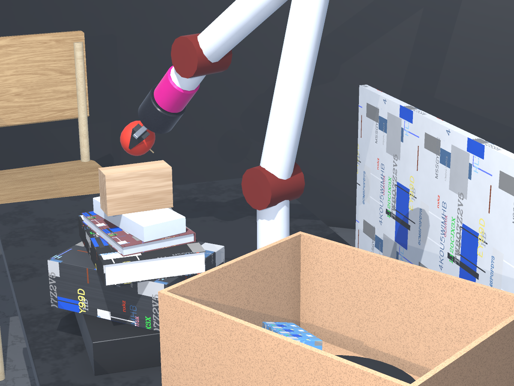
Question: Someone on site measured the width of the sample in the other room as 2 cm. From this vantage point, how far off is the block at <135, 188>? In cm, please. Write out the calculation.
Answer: Real size: about 7.2 cm
Edges: (133, 164), (139, 211)
Apparent size = sqrt((139 - 133)^2 + (211 - 164)^2) = 47 px
Focal length: about 1000 px
Distance from the camera = focal length * real size / apparent size = 1000 * 7.2 / 47 = 153.2 cm
